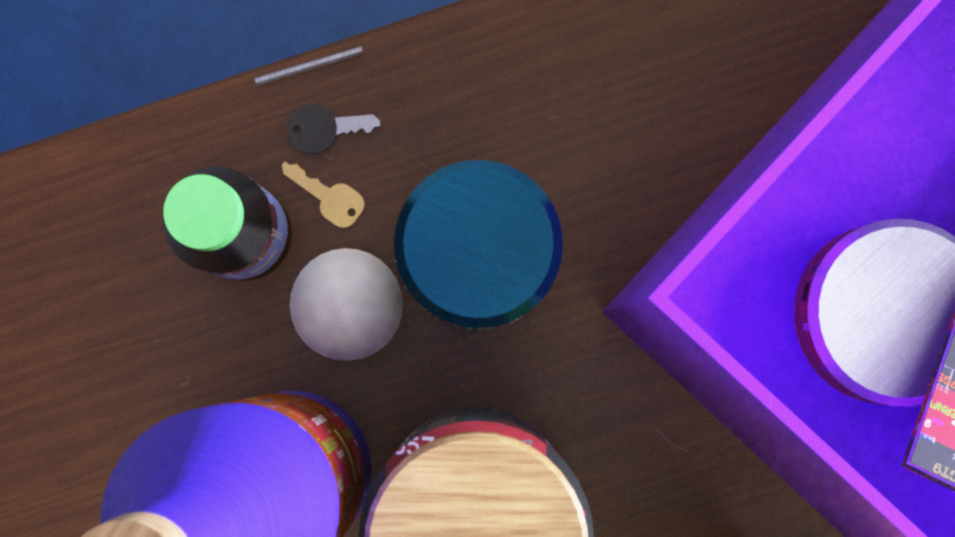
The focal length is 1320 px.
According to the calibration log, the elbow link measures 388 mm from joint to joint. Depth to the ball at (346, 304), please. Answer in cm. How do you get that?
Real size ≈ 5.0 cm
Edges: (290, 304), (402, 304)
Size in the image = 402 − 290 = 112 px
Depth = focal length × real size / size in the image = 1320 × 5.0 / 112 = 58.9 cm
